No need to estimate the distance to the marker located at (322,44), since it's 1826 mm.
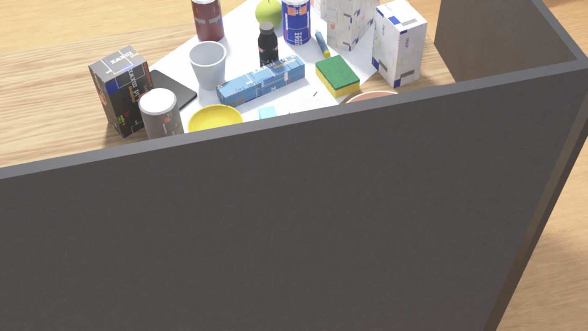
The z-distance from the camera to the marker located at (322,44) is 1826 mm.
